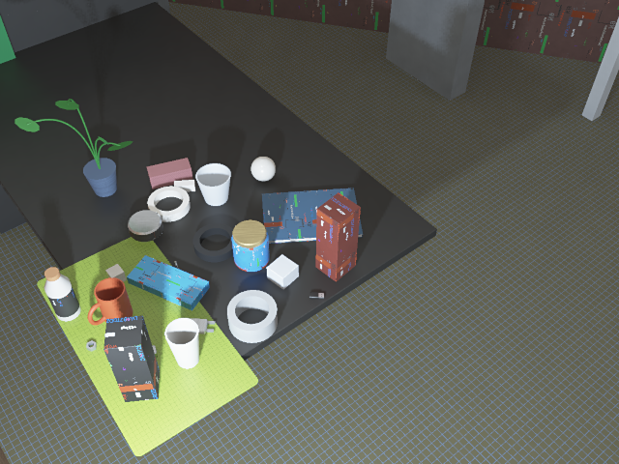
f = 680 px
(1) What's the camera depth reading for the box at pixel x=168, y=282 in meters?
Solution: 1.59 m
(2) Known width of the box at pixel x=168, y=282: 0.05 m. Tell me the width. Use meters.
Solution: 0.05 m
